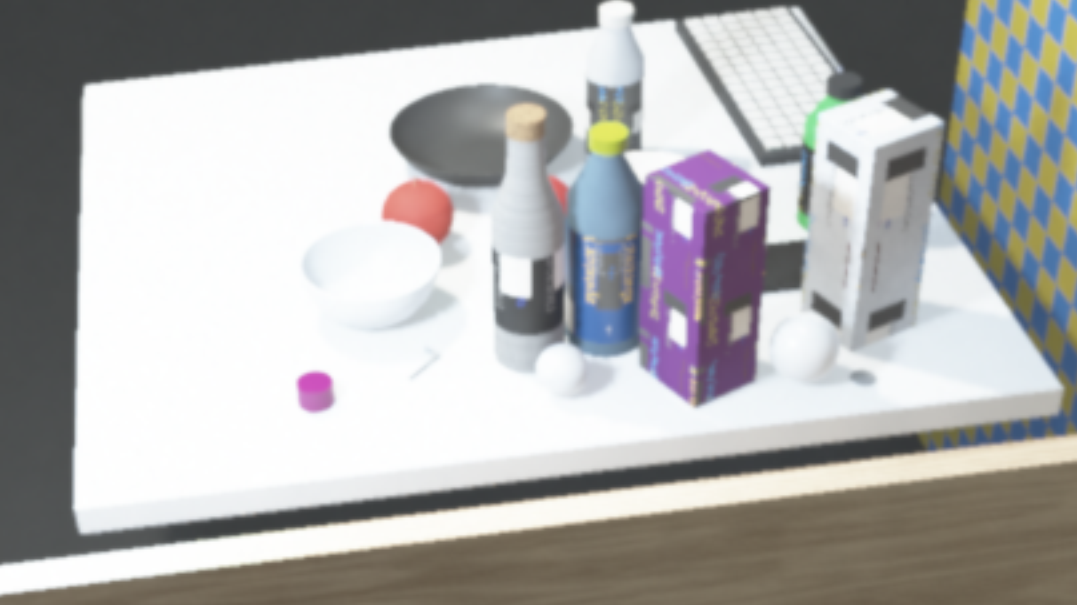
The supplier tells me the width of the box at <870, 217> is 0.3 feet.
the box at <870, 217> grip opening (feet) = 0.3
